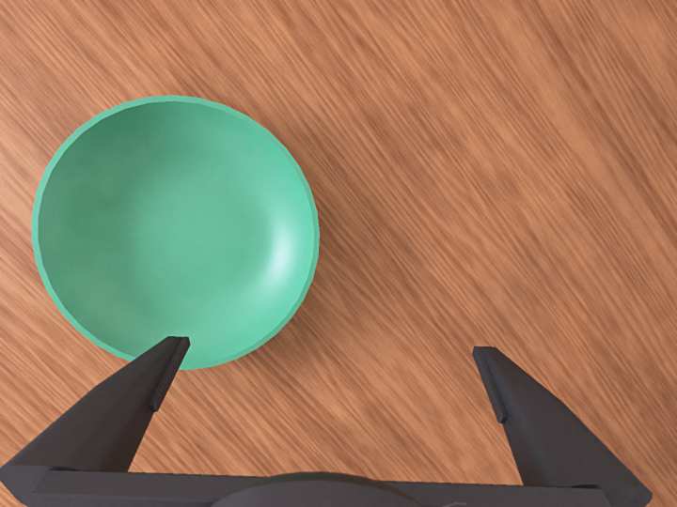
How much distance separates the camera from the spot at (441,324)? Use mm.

249 mm from the camera.

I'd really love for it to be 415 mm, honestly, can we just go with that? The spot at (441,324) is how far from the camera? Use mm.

Depth: 249 mm.

